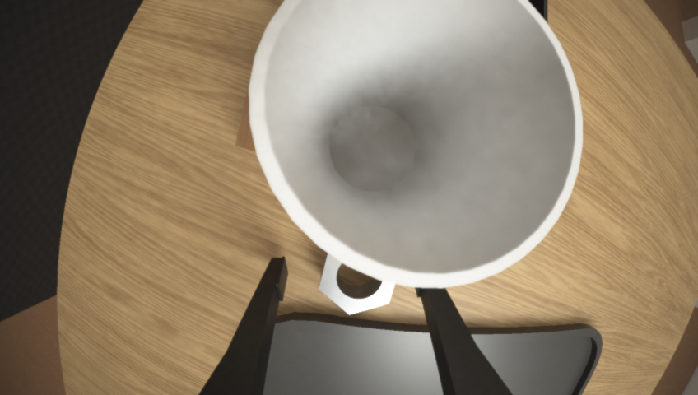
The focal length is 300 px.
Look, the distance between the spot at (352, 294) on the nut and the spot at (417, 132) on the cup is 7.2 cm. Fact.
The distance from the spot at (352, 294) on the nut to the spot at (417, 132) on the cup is 7.2 cm.
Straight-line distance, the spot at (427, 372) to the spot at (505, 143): 12.5 cm.
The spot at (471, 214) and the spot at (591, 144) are 14 cm apart.
